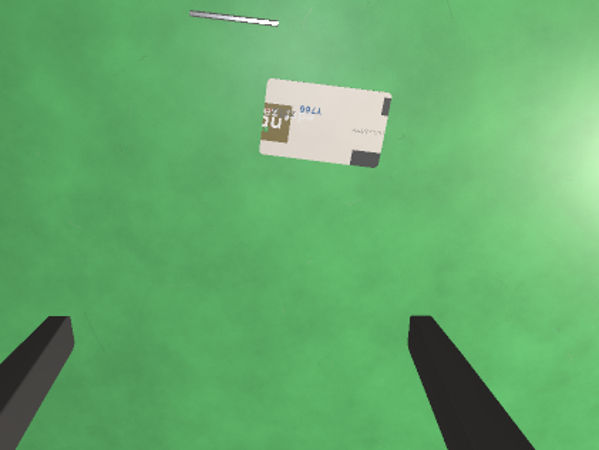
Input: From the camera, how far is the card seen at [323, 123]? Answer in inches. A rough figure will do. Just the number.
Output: 14
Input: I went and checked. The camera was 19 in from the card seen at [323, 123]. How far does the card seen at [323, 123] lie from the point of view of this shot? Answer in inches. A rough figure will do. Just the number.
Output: 19
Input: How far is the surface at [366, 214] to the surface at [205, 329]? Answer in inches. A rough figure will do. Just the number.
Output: 9
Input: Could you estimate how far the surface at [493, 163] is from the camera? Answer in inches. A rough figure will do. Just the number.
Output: 20
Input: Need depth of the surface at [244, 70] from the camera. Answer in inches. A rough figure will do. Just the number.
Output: 18
